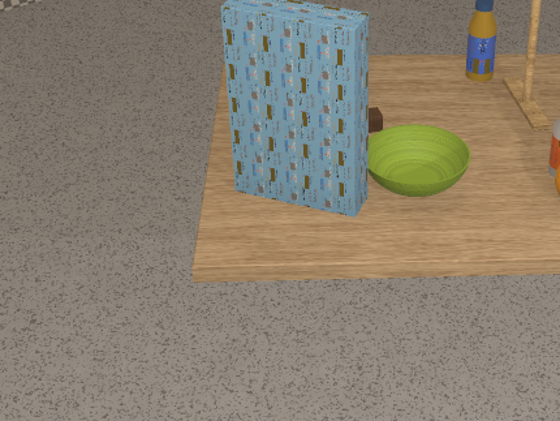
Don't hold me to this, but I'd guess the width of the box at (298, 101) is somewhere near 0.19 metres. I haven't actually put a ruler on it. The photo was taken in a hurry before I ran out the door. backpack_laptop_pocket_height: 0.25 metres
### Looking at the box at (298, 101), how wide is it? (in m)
0.2 metres

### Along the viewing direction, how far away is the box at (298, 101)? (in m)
1.48 metres

